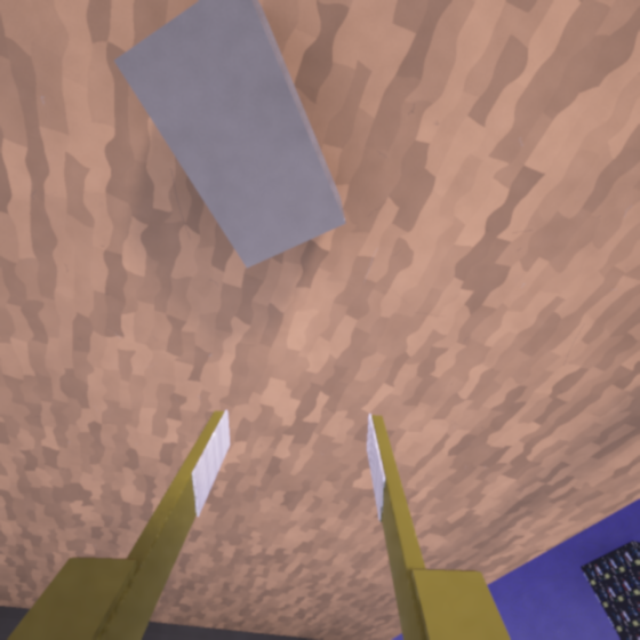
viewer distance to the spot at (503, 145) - 20 cm
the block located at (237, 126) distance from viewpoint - 14.8 cm
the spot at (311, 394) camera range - 32.2 cm
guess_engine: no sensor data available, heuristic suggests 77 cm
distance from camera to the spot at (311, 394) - 32.2 cm
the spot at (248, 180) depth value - 16.1 cm
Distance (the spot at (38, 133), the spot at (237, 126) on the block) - 14.2 cm
